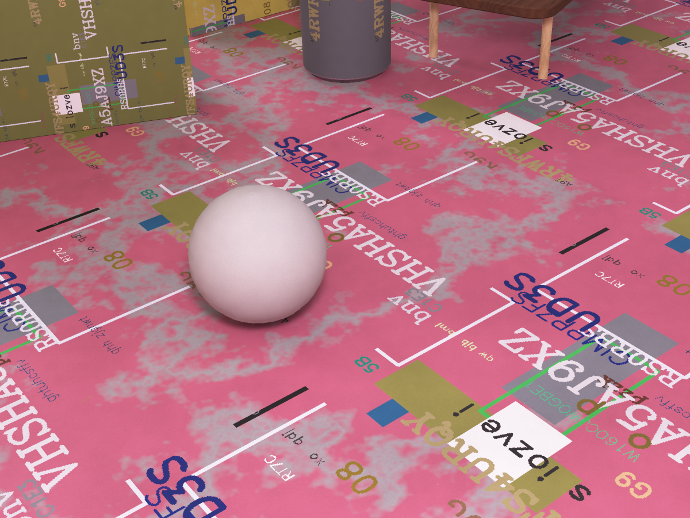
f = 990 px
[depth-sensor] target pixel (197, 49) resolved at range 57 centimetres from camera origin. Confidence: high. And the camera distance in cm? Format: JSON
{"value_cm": 57}
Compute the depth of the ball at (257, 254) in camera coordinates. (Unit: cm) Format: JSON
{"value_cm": 32.3}
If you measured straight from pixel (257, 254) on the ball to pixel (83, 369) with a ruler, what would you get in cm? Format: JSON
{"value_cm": 7.2}
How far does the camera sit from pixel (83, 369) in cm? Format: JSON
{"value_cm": 33.5}
